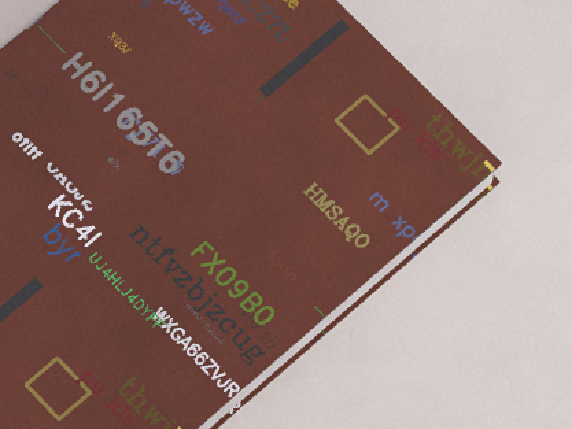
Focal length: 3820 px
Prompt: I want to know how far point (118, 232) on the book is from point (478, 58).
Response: It's about 132 mm.

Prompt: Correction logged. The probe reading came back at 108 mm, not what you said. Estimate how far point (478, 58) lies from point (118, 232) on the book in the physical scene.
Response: From what you told me, 108 mm.

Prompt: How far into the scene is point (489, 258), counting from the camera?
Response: The depth is 981 mm.

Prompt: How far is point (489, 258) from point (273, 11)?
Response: It comes to 85 mm.

